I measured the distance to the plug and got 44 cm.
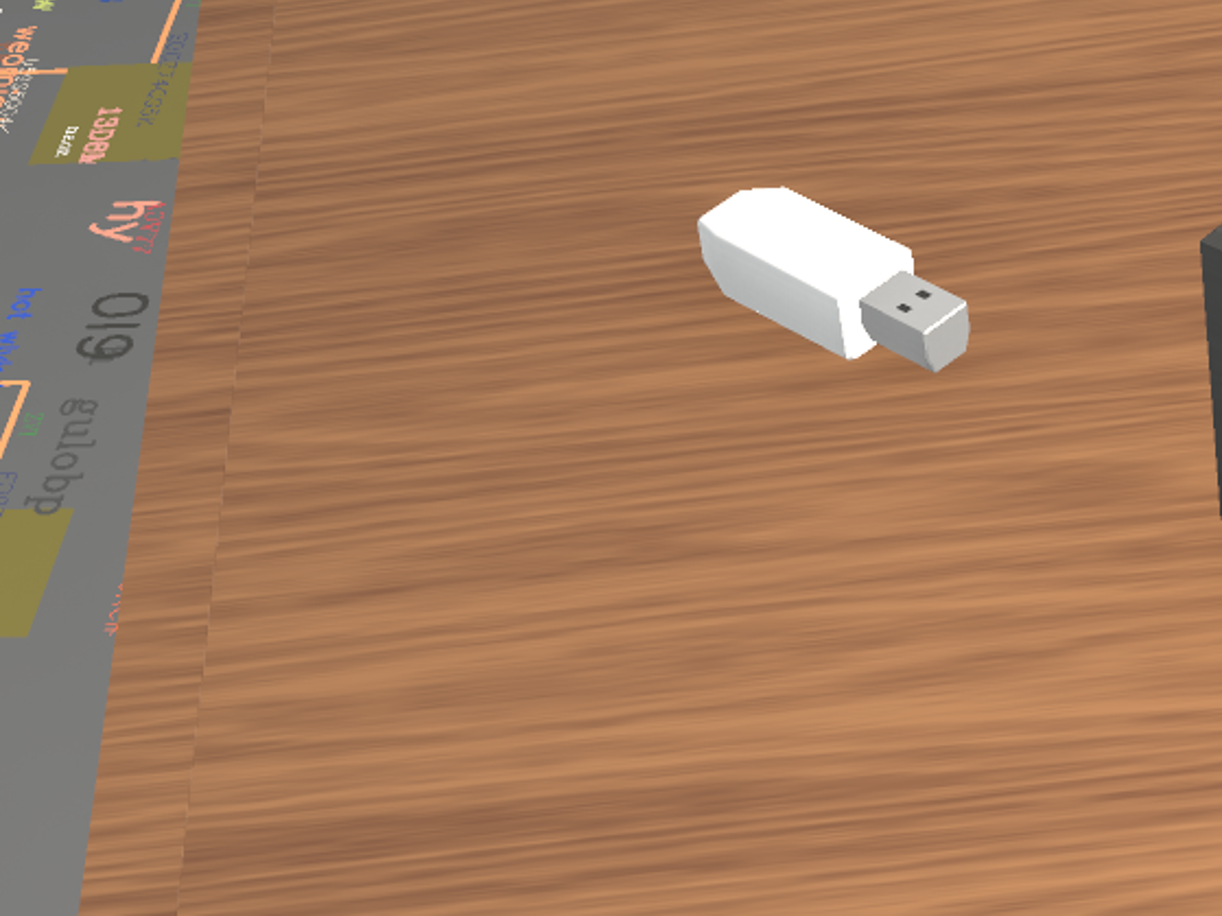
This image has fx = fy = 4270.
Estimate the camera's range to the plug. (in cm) 44 cm
